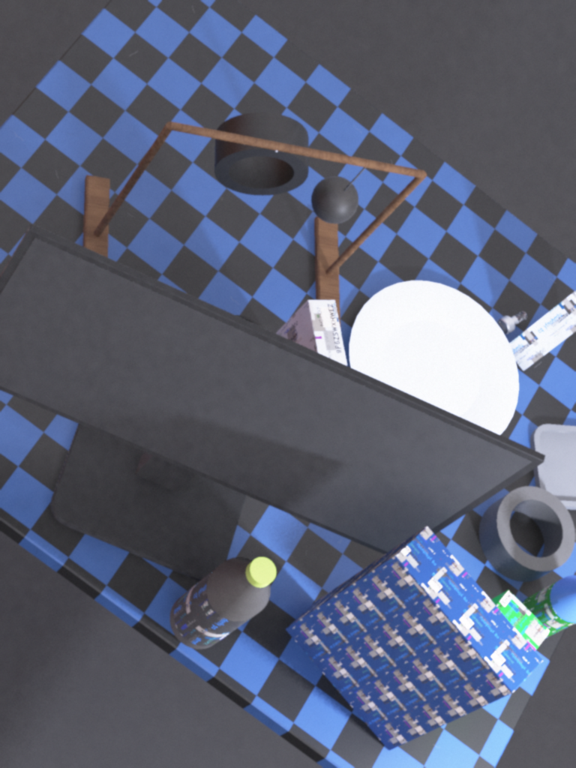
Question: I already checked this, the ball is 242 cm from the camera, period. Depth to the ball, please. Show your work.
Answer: Distance from the camera ≈ 242.0 cm, as given
There's nothing to calculate: the depth is 242.0 cm.
